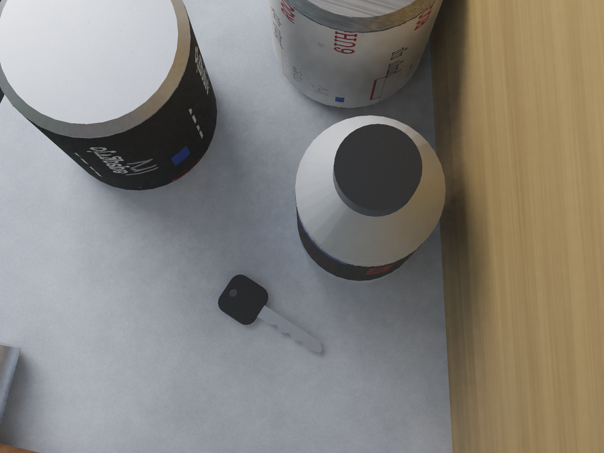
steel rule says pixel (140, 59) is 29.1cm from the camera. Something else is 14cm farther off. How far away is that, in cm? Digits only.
43.1

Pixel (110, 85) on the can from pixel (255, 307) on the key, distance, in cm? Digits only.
12

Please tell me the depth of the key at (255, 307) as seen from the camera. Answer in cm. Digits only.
37.2

